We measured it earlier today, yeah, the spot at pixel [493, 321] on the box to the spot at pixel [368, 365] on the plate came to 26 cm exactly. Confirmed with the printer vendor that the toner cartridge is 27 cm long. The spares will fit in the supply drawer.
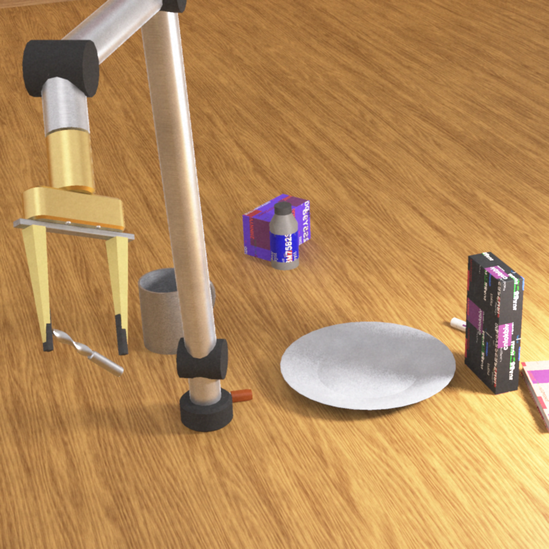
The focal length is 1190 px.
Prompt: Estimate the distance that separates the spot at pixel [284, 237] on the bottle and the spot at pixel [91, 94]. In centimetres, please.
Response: about 110.7 cm

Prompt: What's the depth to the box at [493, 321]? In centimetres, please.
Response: about 200.2 cm

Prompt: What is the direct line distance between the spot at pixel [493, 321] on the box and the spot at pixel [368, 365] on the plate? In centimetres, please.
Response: 26 cm

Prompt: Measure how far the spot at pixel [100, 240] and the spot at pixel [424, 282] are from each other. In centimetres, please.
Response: about 75.6 cm

